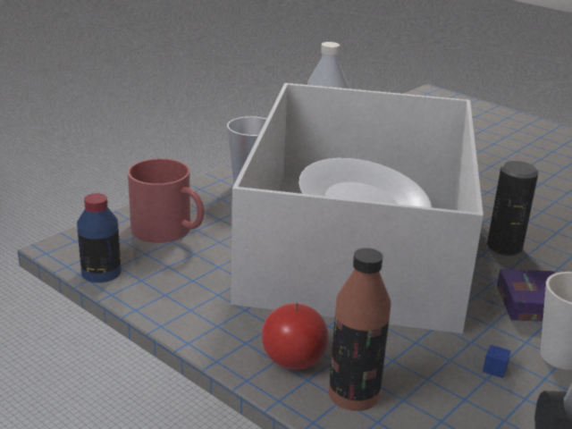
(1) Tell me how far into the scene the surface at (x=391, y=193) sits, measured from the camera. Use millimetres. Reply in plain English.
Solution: Roughly 1224 millimeters.
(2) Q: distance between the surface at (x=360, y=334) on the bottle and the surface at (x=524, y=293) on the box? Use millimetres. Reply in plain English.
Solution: I'd say 322 millimeters.
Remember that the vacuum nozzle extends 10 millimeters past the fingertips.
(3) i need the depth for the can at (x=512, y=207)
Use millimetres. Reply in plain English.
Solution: About 1173 millimeters from the camera.
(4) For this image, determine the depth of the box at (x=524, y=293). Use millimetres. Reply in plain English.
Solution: 1072 millimeters from the camera.
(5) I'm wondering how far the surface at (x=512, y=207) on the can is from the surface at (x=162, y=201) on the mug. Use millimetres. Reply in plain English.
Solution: Close to 503 millimeters.
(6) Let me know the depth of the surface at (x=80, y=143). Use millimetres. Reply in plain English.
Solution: Looks like 3144 millimeters.
